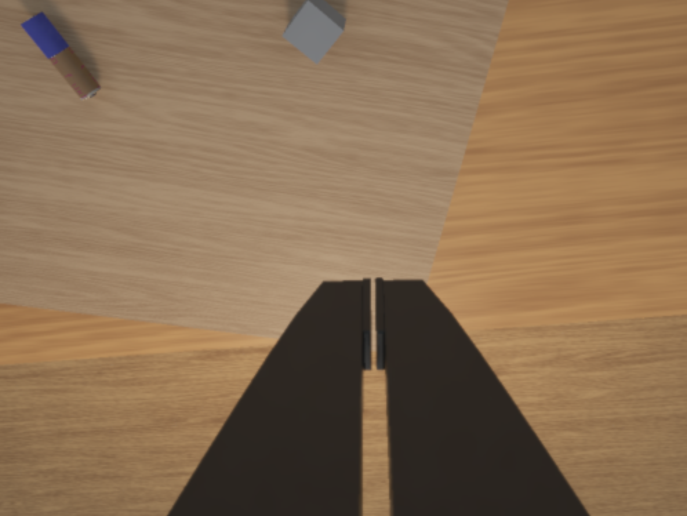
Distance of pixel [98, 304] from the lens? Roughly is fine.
Approximately 18in.
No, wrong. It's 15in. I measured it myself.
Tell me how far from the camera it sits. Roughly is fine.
15in.
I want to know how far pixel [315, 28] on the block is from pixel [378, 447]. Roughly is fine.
Approximately 54in.
